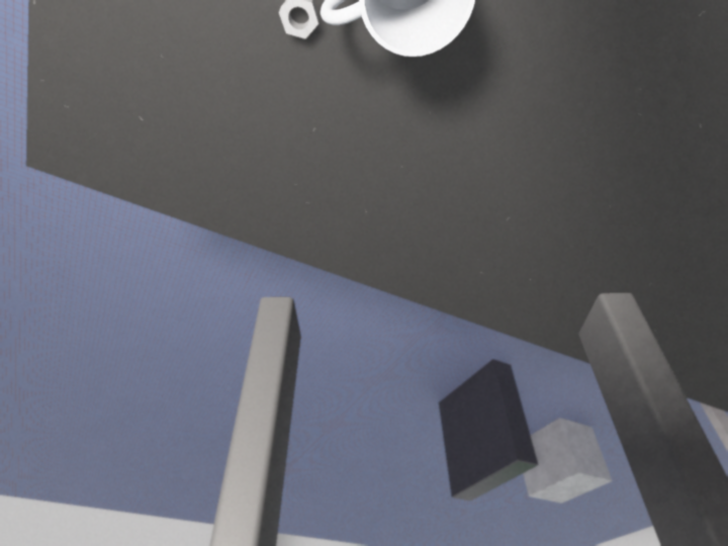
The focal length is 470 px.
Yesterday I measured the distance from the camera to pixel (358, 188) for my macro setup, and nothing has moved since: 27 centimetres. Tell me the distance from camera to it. 27 centimetres.
